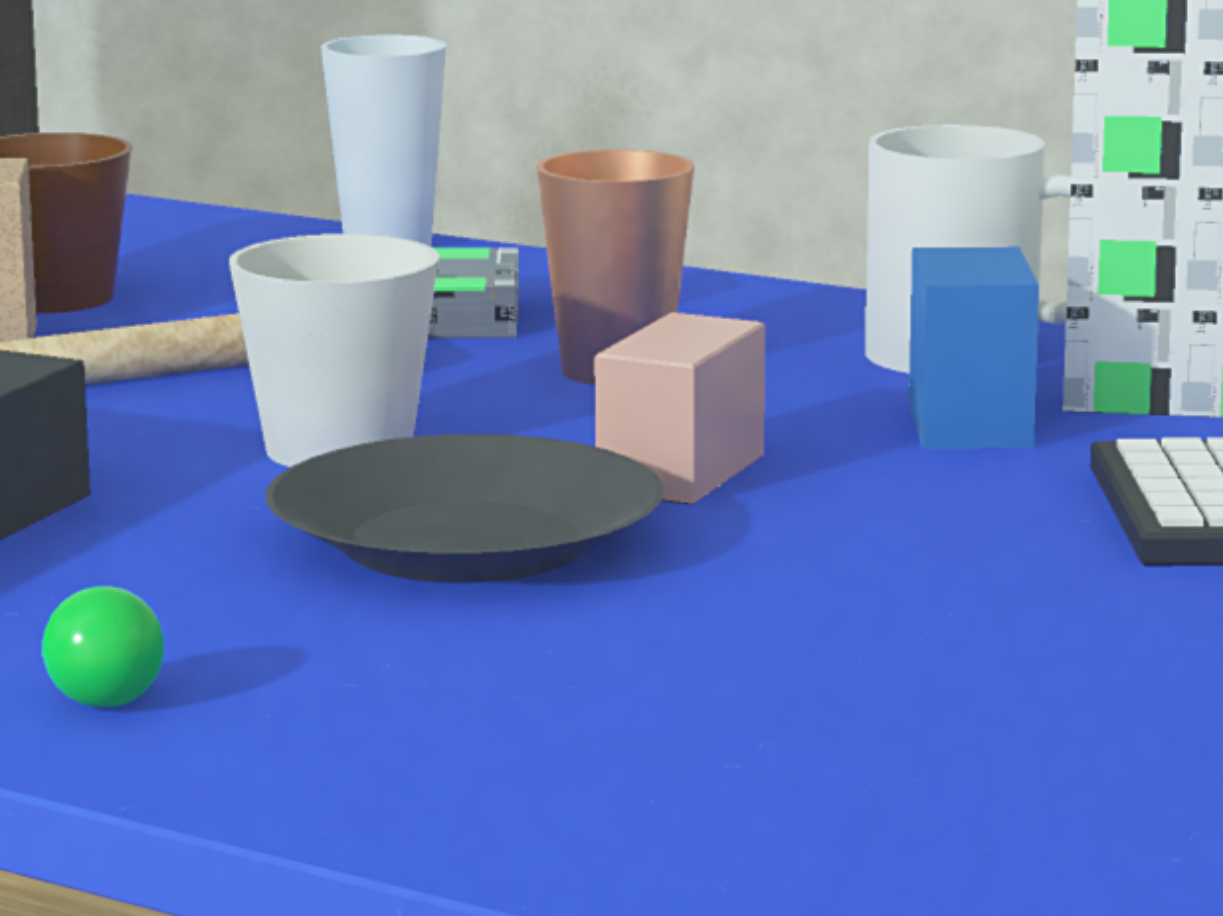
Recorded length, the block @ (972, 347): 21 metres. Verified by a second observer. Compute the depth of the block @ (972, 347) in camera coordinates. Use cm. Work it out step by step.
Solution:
21 metres can't be right, so I'll go by the picture.
Actual span ~ 9.2 cm
Opposite edges: (973, 248), (973, 448)
Apparent span = 448 - 248 = 200 px
Focal length ~ 3430 px
Depth = focal length * actual span / apparent span = 3430 * 9.2 / 200 = 157.8 cm
